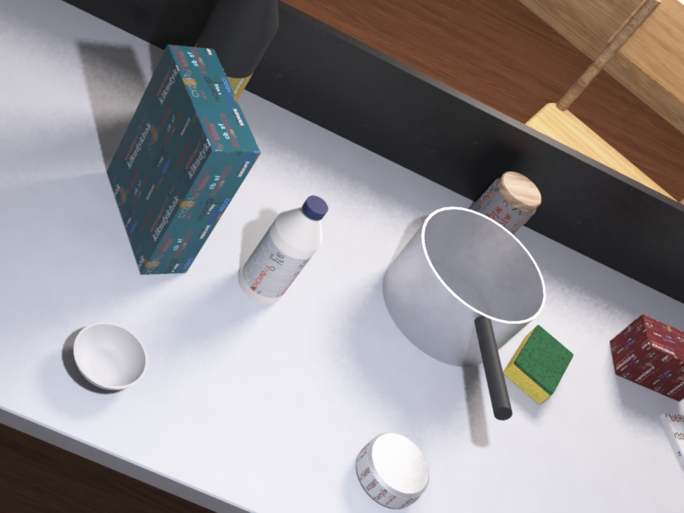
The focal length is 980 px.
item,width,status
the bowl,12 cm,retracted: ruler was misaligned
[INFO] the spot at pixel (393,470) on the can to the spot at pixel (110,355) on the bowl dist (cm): 35.9
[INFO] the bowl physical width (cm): 8.3
